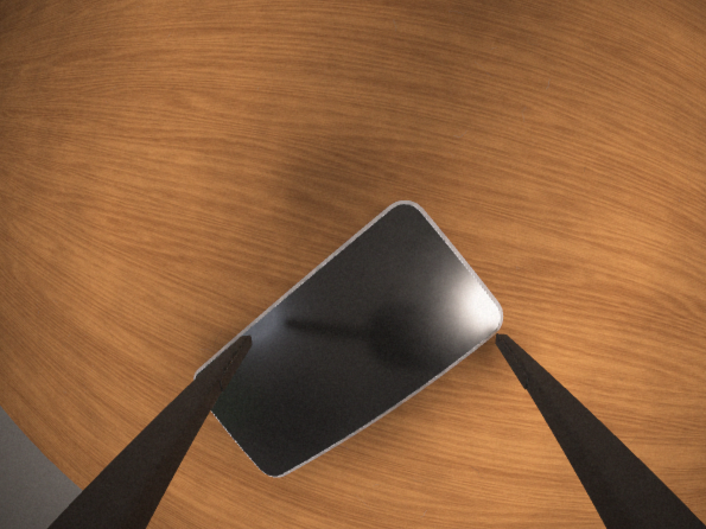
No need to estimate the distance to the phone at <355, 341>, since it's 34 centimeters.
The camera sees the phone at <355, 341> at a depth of 34 centimeters.
